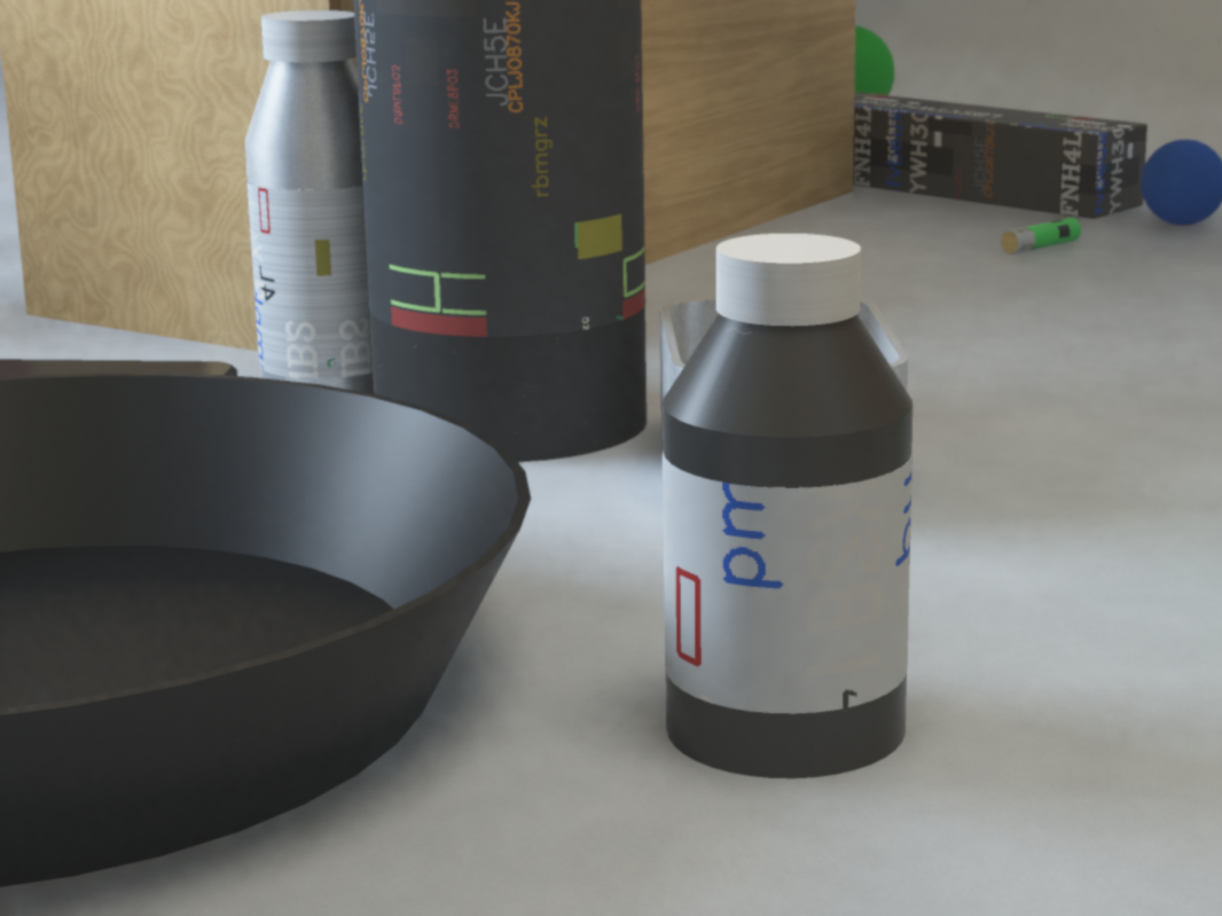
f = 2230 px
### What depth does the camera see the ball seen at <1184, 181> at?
1.017 metres

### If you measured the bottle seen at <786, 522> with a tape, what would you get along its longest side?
0.114 metres

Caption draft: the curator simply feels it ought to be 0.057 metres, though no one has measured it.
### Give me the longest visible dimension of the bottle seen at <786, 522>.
0.114 metres

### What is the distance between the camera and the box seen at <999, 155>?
1.081 metres

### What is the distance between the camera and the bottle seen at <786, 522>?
0.452 metres

